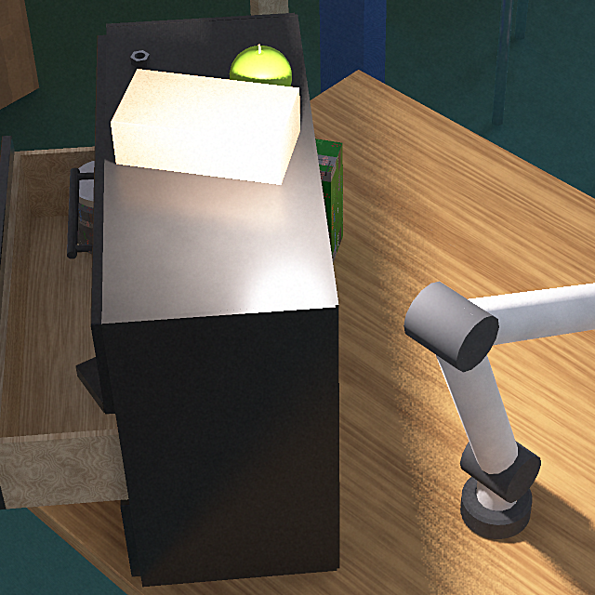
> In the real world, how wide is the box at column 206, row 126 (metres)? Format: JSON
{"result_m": 0.11}
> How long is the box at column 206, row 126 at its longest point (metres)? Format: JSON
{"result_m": 0.19}
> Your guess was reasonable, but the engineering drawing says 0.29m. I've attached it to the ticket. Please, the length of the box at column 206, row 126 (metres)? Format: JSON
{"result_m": 0.29}
